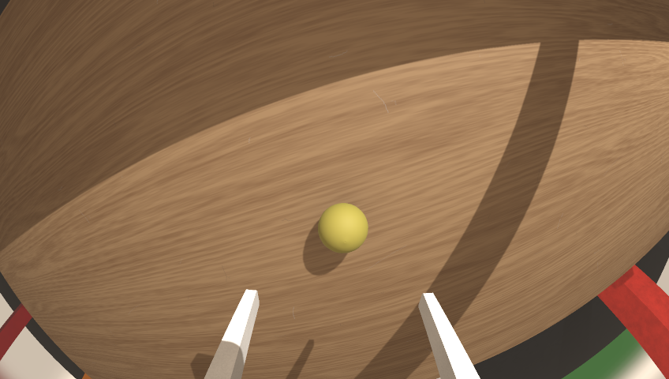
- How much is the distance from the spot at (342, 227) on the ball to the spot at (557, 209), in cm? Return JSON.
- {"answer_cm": 28.3}
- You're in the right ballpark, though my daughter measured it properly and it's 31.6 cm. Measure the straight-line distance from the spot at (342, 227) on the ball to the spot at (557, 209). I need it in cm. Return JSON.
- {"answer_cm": 31.6}
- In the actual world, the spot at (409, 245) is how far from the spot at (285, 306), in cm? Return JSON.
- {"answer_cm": 17.5}
